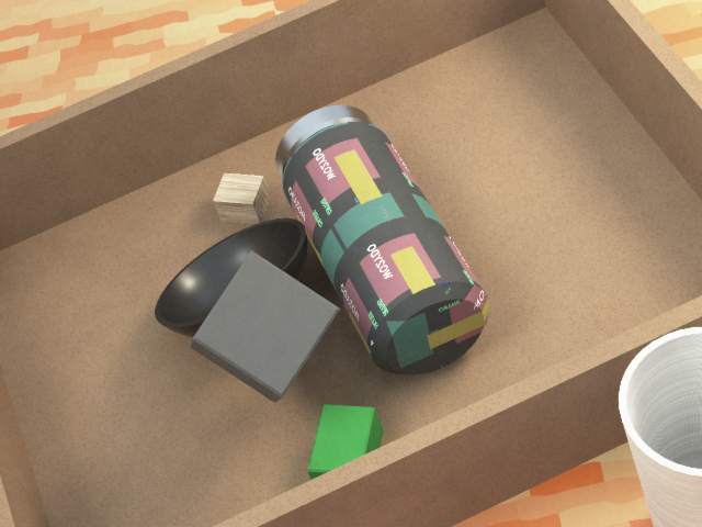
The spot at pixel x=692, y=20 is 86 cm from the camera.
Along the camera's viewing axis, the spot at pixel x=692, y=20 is 86 cm out.
